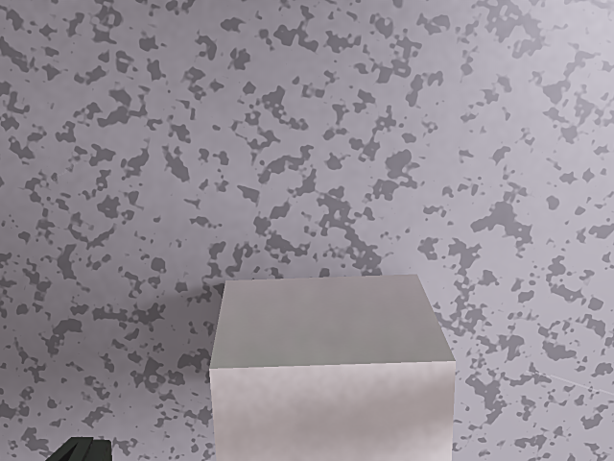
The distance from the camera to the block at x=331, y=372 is 0.129 m.
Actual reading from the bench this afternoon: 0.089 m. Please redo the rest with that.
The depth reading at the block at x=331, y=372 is 0.089 m.
